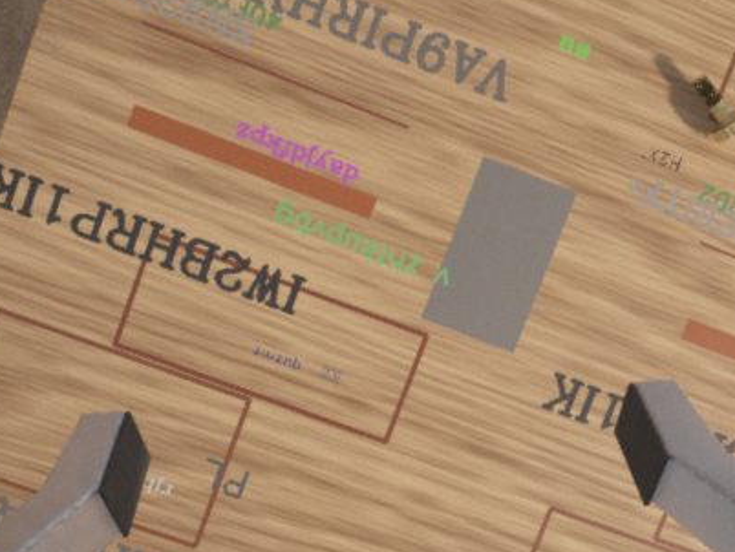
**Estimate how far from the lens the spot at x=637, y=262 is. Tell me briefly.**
The distance from the camera to the spot at x=637, y=262 is 23.7 centimeters.

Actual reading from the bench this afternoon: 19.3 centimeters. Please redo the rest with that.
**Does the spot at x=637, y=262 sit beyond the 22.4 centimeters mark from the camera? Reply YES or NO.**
NO.

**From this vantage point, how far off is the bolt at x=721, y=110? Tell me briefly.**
The distance from the camera to the bolt at x=721, y=110 is 18.3 centimeters.

